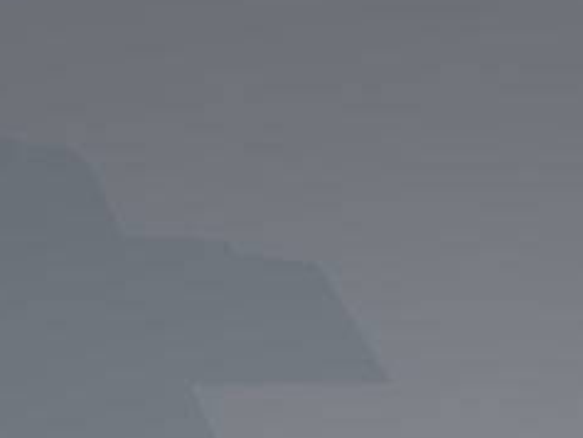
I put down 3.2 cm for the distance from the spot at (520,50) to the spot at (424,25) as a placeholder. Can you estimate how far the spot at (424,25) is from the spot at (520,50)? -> 6.6 cm
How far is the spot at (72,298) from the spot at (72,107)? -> 14.9 cm
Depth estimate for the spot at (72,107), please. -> 37.5 cm
